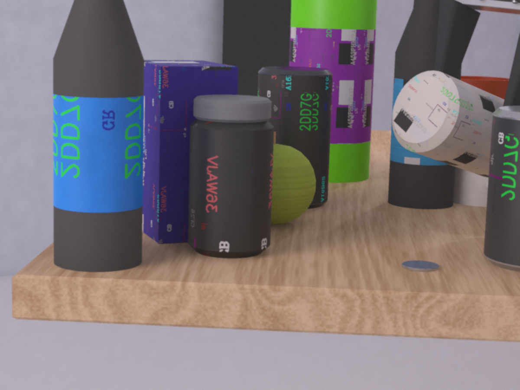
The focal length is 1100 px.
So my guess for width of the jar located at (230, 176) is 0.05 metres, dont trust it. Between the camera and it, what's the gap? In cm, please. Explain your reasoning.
Actual span: about 5.9 cm
Edge pixels: (189, 175), (272, 177)
Apparent span = sqrt((272 - 189)^2 + (177 - 175)^2) = 83 px
Distance from the camera = focal length * actual span / apparent span = 1100 * 5.9 / 83 = 78.2 cm
